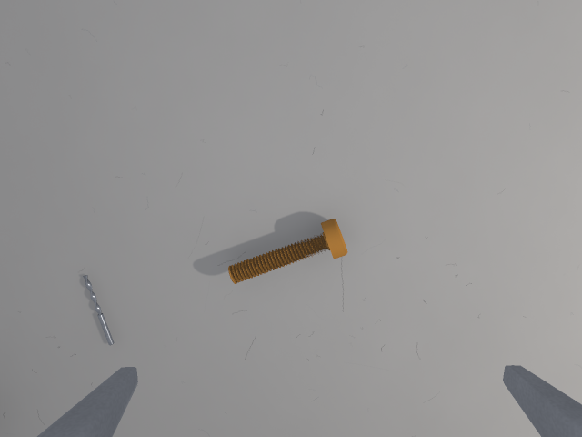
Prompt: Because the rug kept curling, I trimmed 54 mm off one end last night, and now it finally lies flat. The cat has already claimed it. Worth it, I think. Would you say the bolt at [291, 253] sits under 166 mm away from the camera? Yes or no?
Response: No.

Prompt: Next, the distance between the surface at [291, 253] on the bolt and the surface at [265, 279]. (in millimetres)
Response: ~32 mm.

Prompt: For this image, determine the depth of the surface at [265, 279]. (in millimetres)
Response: ~255 mm.

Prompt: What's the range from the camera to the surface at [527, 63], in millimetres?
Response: ~226 mm.

